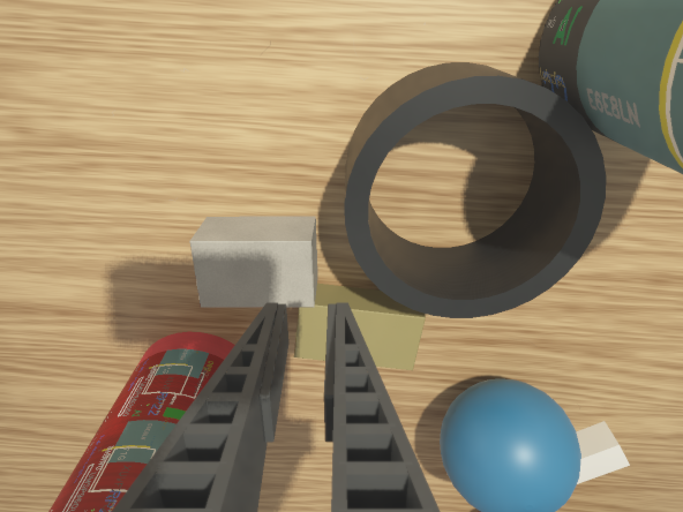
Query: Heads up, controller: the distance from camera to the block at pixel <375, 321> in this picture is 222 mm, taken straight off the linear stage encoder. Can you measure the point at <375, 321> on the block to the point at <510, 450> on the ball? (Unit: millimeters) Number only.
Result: 79
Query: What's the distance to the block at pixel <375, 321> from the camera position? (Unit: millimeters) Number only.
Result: 222
